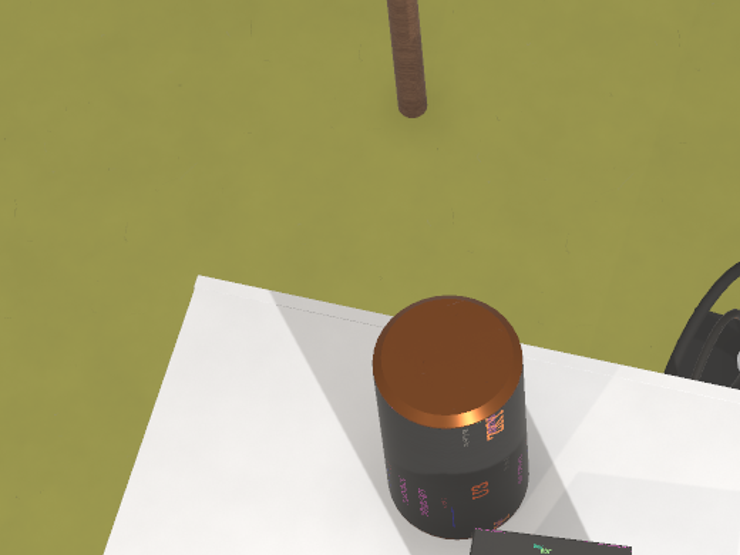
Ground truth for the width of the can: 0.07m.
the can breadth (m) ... 0.07
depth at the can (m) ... 1.57
